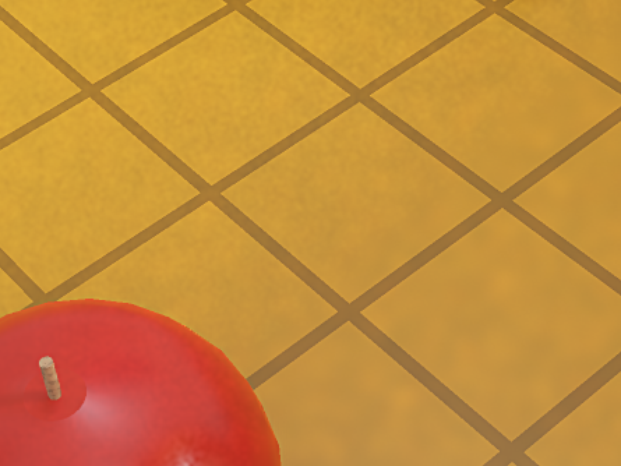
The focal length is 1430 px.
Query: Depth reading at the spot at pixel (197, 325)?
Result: 14.5 in.
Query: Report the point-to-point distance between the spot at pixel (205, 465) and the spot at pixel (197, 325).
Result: 4.2 in.
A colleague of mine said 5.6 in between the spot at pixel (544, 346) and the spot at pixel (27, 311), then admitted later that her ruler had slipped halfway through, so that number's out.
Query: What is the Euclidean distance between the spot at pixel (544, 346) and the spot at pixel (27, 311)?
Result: 5.4 in.
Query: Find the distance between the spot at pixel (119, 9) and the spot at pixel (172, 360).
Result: 8 in.
